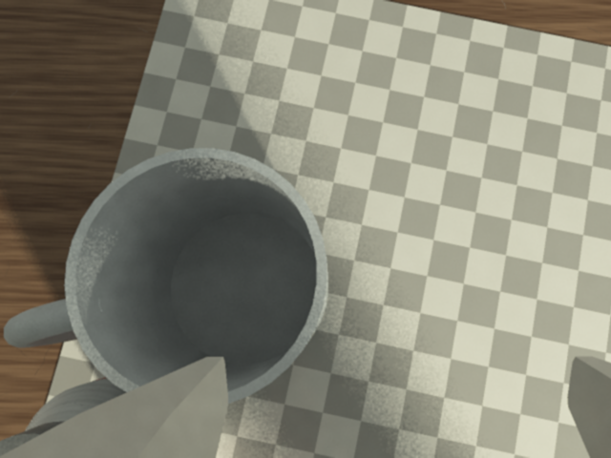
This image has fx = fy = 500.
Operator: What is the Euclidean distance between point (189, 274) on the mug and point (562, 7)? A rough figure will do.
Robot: Somewhere around 9 in.
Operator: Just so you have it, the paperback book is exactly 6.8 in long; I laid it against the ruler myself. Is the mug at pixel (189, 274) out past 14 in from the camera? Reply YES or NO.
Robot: NO
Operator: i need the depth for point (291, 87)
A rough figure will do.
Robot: Approximately 10 in.
